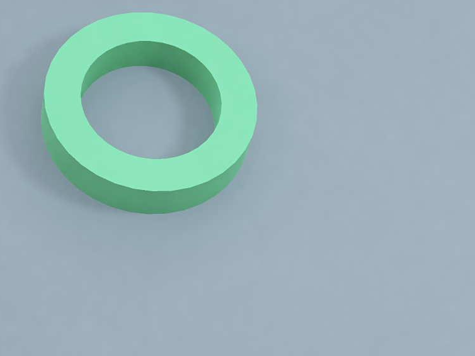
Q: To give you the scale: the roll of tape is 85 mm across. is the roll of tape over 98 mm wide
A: no
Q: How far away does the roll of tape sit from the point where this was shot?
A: Depth: 627 mm.
